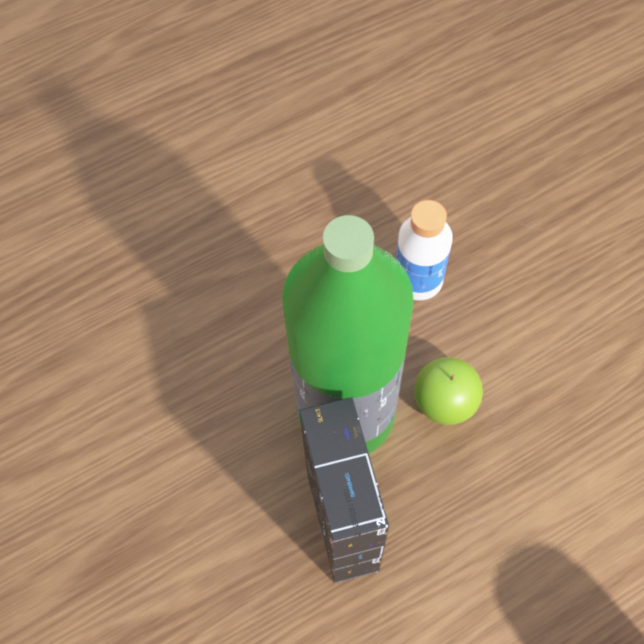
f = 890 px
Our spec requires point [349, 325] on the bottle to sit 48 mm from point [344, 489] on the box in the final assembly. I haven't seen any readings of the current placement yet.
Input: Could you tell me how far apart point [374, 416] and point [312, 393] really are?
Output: 65 mm
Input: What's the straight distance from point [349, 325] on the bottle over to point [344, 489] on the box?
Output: 114 mm
